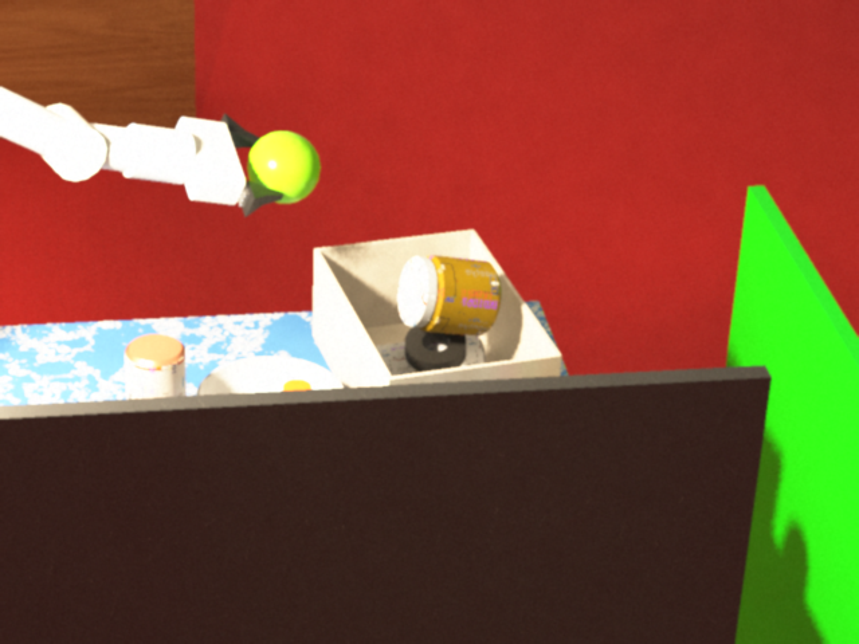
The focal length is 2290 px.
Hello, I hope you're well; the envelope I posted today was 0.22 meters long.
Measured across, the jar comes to 0.08 meters.
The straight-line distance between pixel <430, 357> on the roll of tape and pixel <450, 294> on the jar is 0.09 meters.
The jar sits 2.56 meters from the camera.
